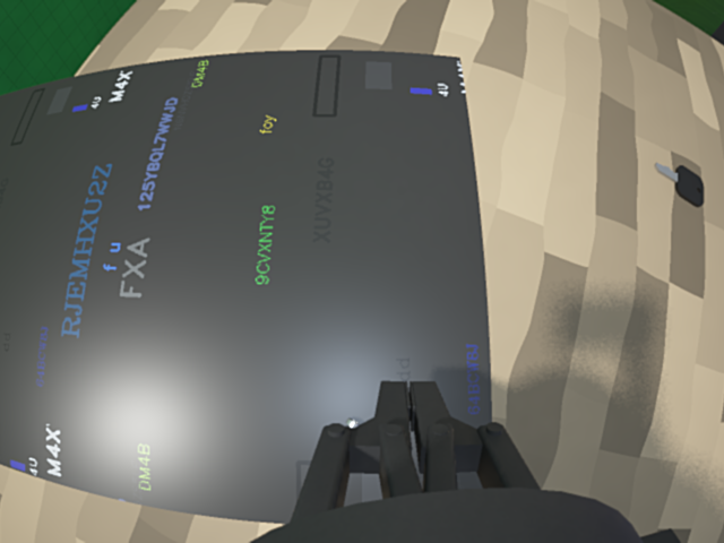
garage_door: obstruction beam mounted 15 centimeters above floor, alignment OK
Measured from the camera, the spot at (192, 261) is 19 centimeters away.
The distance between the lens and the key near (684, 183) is 21 centimeters.
